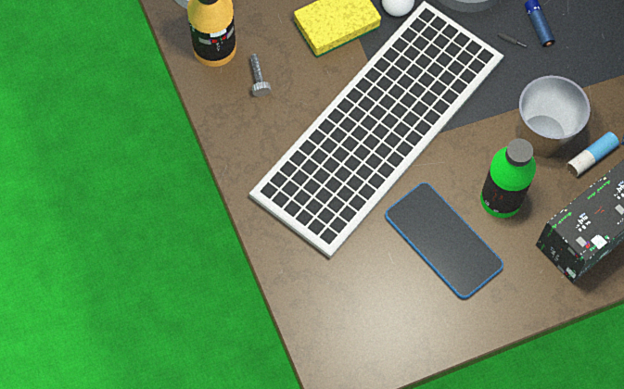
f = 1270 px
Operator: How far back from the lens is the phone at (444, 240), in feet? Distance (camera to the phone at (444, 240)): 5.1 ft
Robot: 5.1 ft
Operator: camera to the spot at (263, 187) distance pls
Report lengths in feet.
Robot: 5.1 ft
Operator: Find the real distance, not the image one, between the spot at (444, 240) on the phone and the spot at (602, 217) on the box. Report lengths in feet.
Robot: 0.6 ft
